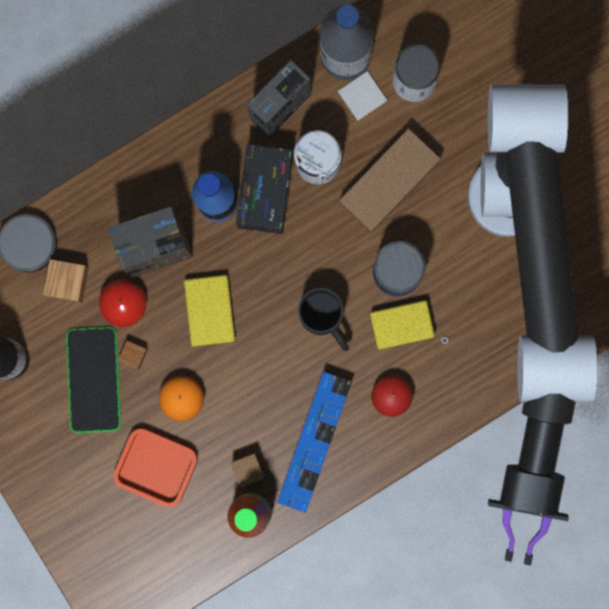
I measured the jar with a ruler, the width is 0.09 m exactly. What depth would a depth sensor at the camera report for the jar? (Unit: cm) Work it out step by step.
Real span ≈ 9.0 cm, as given
Endpoints: (295, 157), (341, 157)
Span in the image = 341 − 295 = 46 px
Focal length ≈ 2030 px
Depth = focal length × real span / span in the image = 2030 × 9.0 / 46 = 397.2 cm
